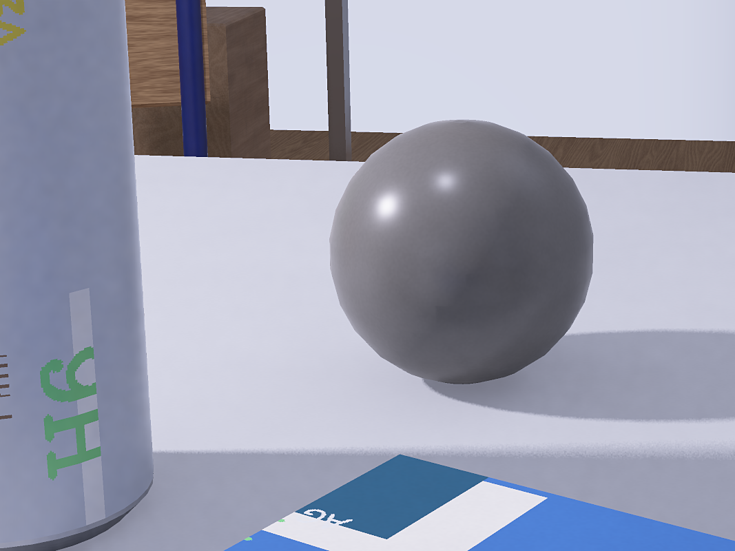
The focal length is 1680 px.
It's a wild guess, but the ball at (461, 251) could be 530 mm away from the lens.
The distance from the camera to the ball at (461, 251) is 333 mm.
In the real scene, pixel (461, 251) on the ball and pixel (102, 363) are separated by 84 mm, point to point.
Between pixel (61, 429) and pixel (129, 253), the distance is 32 mm.
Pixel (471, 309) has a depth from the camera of 336 mm.
